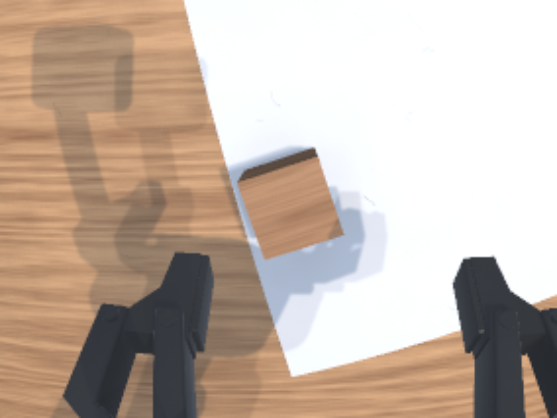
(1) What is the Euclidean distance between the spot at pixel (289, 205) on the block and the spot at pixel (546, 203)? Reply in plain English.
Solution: They're about 14 cm apart.
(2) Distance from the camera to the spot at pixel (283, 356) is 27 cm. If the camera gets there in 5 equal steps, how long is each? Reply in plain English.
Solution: That comes to 5.4 cm.
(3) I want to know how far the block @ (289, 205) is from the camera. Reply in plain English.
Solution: 21.4 cm.
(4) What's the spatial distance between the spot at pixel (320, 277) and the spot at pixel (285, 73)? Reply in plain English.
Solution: It comes to 10.3 cm.
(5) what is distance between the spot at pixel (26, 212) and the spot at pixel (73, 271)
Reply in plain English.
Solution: It comes to 4.1 cm.
